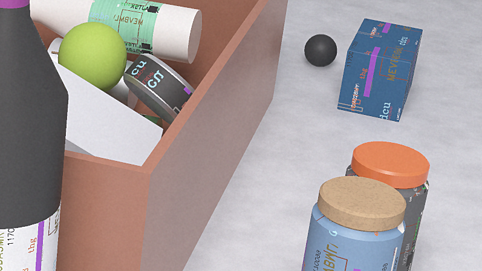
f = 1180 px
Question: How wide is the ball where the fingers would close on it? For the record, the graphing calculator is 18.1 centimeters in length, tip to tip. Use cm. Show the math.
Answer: Distance from the camera ~ 152.3 cm
Edges: (309, 62), (332, 38)
Size in pixels = sqrt((332 - 309)**2 + (62 - 38)**2) = 33 px
Actual size = distance from the camera * size in pixels / focal length = 152.3 * 33 / 1180 = 4.3 cm
